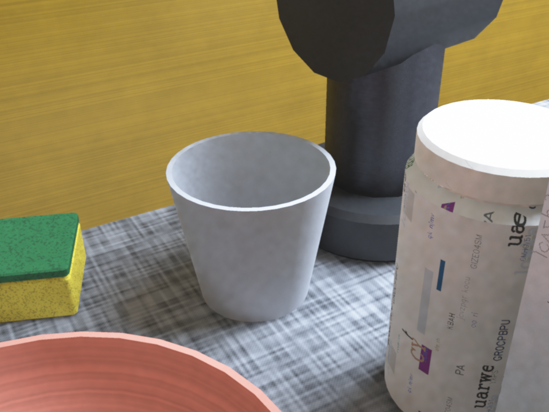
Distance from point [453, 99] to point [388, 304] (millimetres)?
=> 590
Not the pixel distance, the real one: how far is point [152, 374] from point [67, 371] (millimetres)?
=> 36
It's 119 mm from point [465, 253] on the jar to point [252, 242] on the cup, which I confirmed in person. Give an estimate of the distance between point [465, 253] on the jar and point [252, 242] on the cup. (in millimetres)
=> 119
